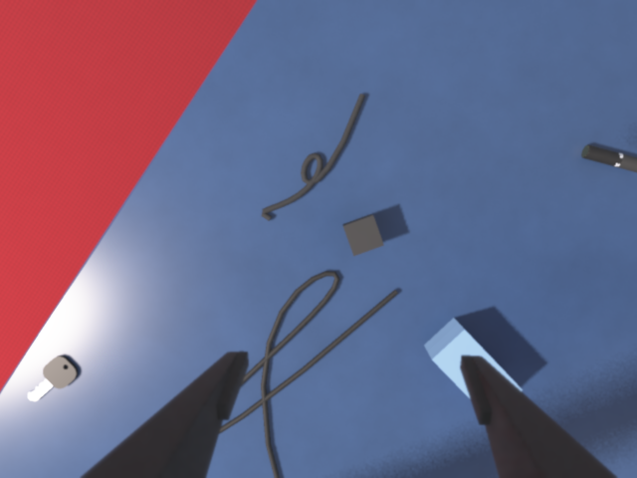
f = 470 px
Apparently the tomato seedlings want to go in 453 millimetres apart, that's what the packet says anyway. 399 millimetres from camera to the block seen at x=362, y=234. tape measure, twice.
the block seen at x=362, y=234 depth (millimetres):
399
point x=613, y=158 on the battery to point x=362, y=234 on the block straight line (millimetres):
232
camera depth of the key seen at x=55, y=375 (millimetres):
450
